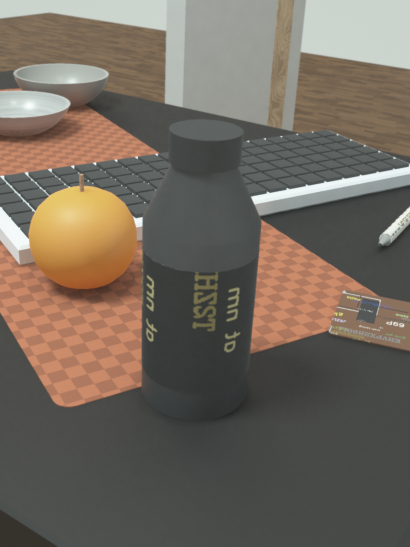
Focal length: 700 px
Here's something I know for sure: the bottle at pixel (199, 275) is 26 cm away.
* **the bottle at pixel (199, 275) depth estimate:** 26 cm
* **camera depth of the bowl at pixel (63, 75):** 75.9 cm
